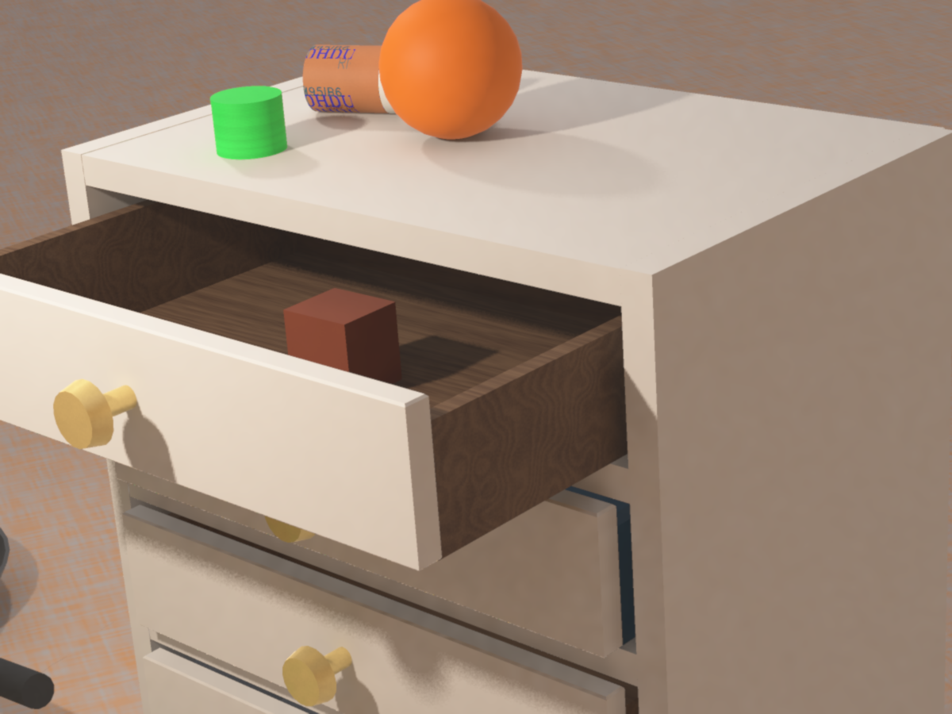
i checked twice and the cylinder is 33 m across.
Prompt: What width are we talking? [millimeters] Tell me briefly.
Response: Roughly 33 millimetres. The 33 m figure must have the wrong number or unit.

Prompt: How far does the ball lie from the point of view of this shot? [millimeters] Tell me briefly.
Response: Roughly 908 millimetres.

